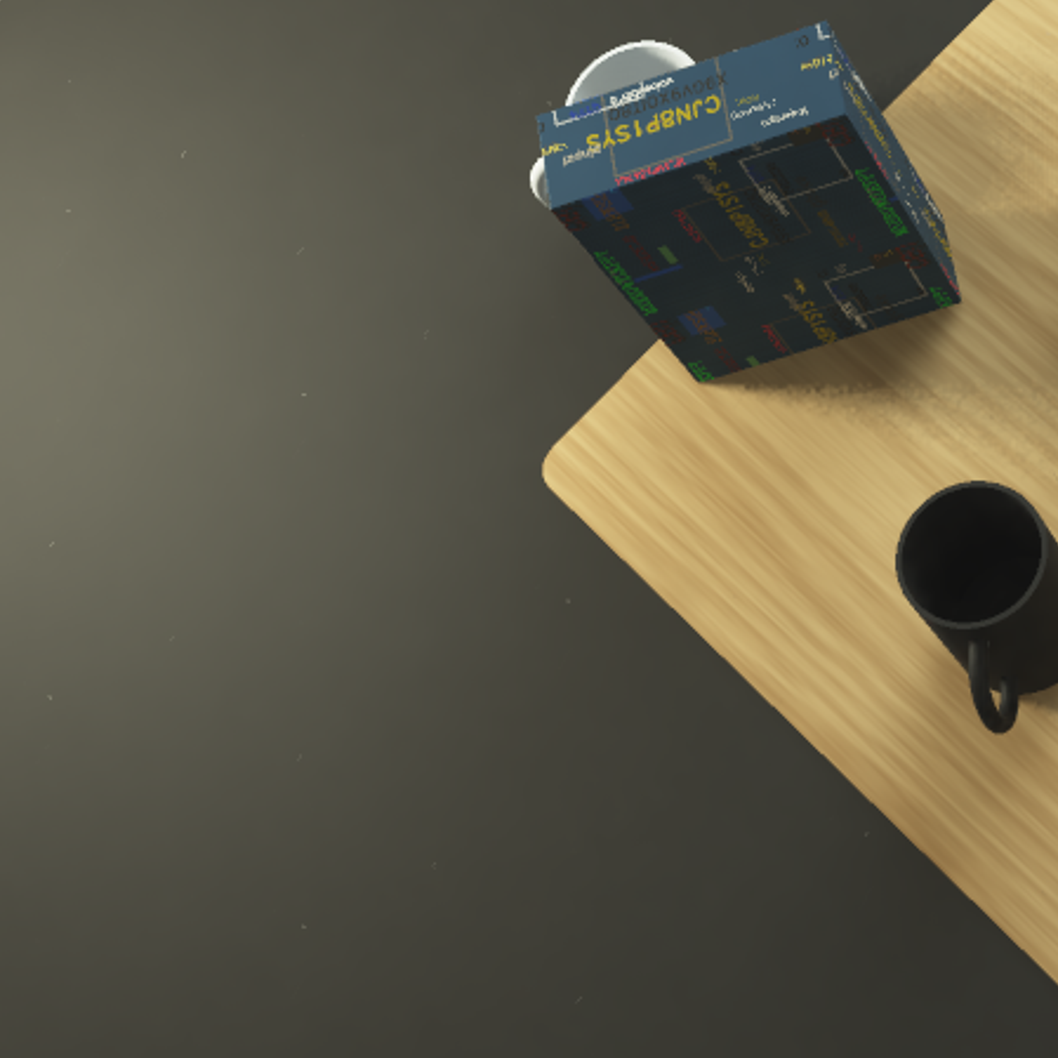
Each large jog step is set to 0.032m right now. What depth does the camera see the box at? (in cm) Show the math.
Actual span: about 17.3 cm
Opposite edges: (595, 259), (906, 157)
Span in the image = sqrt((906 - 595)^2 + (259 - 157)^2) = 327 px
Focal length: about 2990 px
Distance = focal length * actual span / span in the image = 2990 * 17.3 / 327 = 158.2 cm
